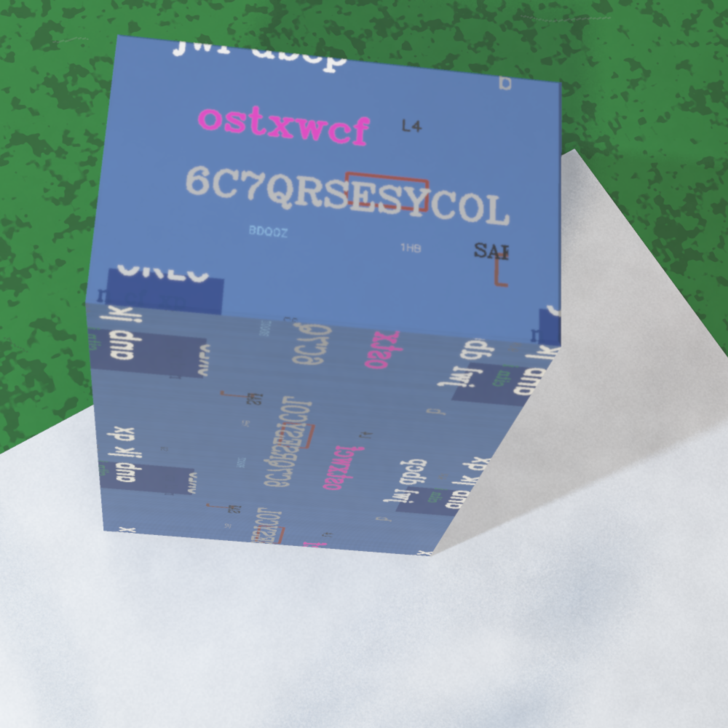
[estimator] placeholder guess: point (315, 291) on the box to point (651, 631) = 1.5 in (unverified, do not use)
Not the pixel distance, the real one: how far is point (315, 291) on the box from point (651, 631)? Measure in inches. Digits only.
7.9

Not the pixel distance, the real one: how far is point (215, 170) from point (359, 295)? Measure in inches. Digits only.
1.5

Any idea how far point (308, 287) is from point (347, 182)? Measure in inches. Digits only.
1

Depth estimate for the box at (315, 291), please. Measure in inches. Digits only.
12.7

